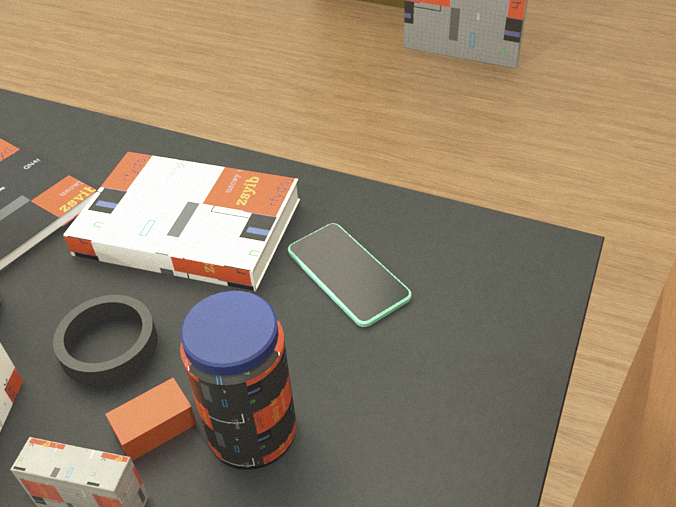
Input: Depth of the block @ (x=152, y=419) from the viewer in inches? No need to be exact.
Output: 25
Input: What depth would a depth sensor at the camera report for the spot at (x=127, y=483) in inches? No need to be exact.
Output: 23
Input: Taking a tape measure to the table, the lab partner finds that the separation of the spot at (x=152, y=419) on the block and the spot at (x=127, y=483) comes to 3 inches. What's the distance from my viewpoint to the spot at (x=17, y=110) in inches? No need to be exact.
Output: 42
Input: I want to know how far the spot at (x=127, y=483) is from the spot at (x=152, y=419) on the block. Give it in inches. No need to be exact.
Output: 3
